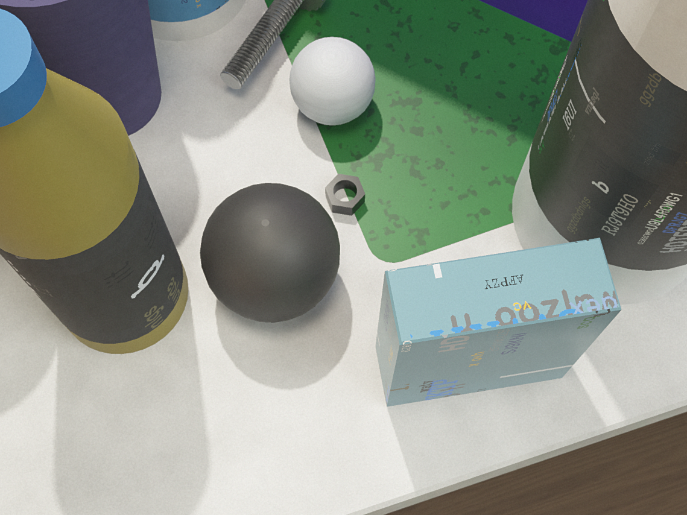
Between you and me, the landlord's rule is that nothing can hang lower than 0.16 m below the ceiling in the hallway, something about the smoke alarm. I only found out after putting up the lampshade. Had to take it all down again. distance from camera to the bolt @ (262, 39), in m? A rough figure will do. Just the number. 0.42
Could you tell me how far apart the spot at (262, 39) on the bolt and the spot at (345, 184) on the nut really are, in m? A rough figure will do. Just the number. 0.08
